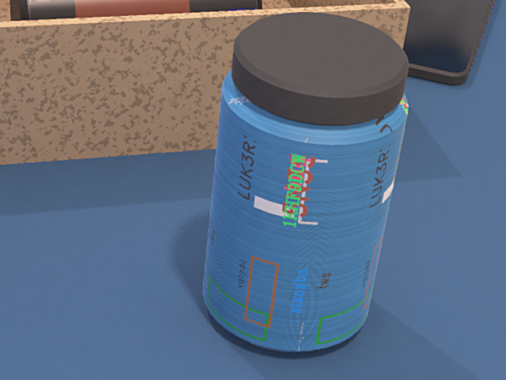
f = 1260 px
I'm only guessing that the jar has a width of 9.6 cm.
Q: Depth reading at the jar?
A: The jar sits about 46.9 cm away.
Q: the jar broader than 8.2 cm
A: No.
